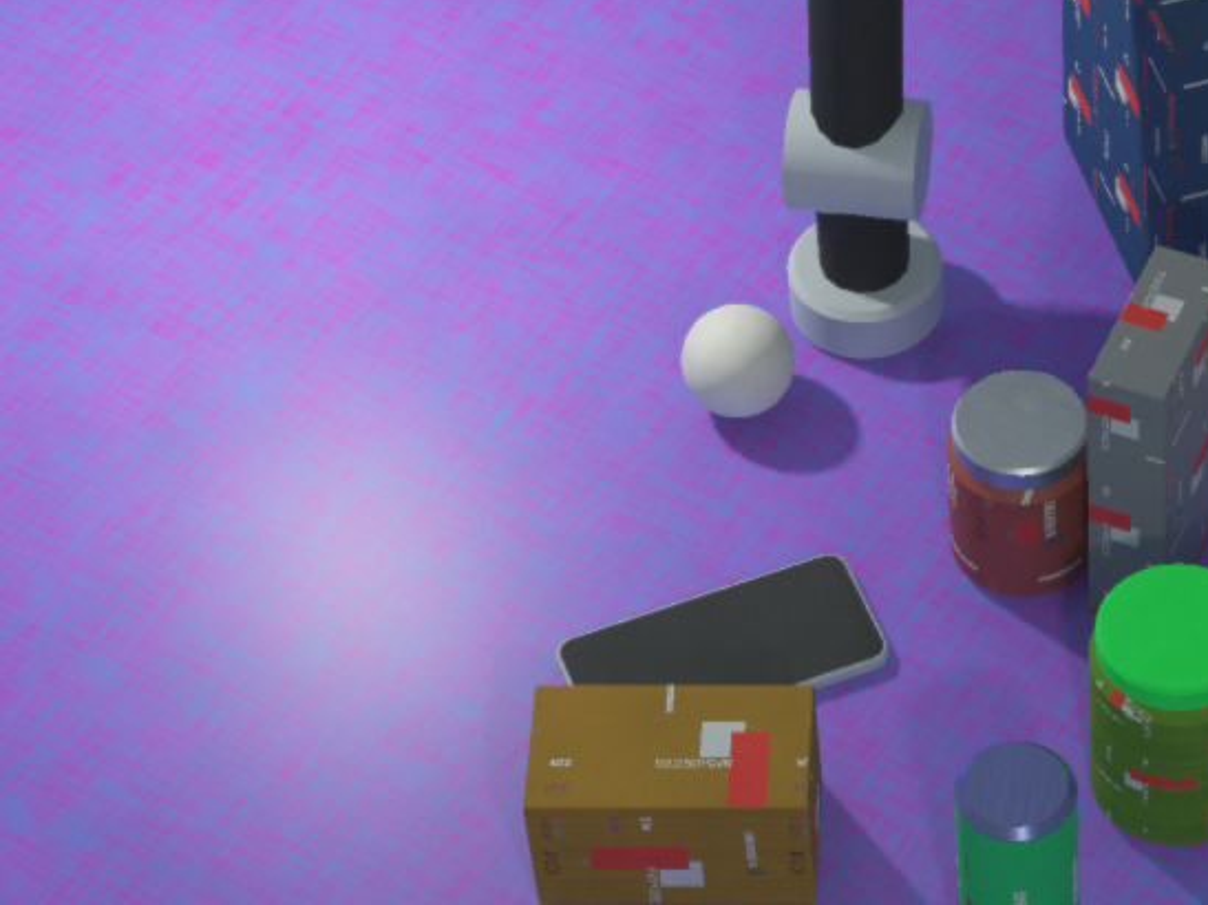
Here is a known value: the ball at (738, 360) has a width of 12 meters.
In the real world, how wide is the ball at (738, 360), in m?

That 12 meters doesn't fit this picture. I'd estimate 0.05 meters.

